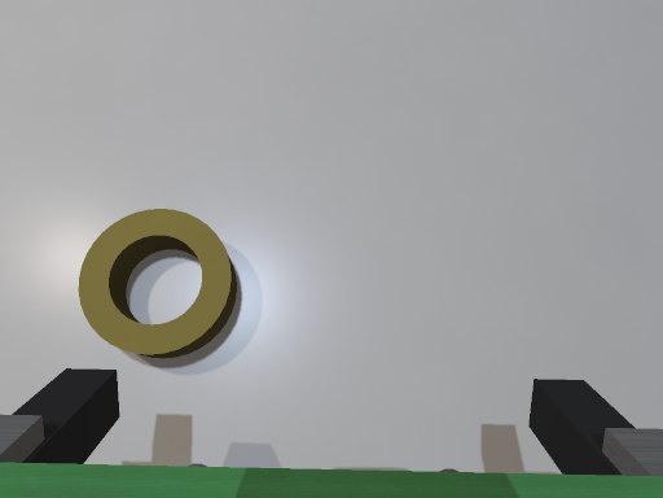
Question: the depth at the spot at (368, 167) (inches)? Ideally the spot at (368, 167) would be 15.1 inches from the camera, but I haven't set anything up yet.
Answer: 8.5 inches

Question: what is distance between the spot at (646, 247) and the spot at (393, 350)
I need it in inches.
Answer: 4.7 inches

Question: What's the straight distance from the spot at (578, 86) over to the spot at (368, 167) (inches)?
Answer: 4.2 inches

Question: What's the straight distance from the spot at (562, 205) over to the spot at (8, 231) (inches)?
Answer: 8.9 inches

